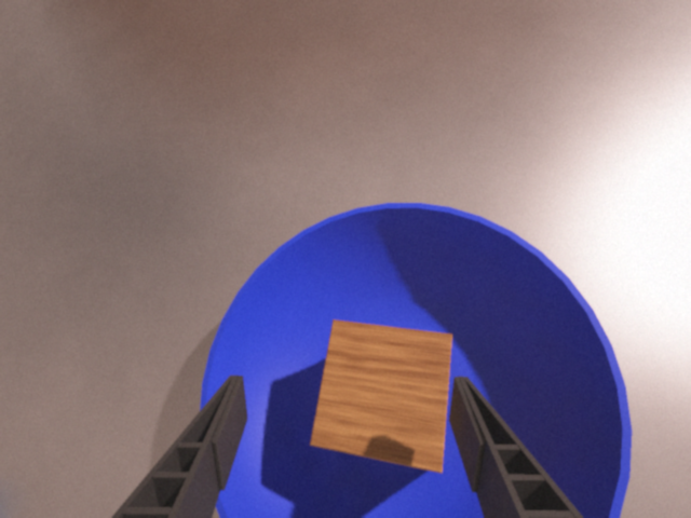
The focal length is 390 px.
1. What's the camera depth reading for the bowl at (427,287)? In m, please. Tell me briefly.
Estimated at 0.217 meters.
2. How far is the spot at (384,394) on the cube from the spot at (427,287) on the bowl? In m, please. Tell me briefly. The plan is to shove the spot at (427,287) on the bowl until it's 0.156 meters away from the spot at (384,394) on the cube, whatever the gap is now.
Close to 0.077 meters.
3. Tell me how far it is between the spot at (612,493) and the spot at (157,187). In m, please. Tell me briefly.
Approximately 0.321 meters.
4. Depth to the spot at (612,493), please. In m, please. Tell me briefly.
About 0.139 meters from the camera.
